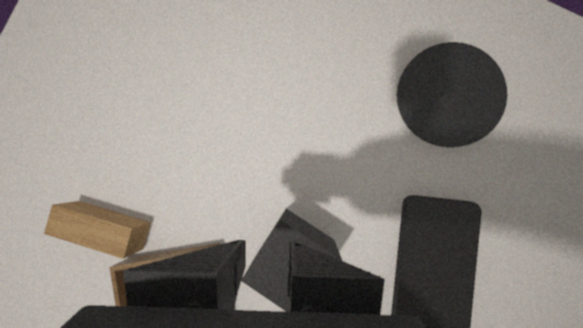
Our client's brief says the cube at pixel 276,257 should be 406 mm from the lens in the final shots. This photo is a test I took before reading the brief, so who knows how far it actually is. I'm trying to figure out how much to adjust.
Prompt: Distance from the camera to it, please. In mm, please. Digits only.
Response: 191

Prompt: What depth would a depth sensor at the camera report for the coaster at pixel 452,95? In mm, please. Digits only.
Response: 237

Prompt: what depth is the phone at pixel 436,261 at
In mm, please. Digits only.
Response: 231

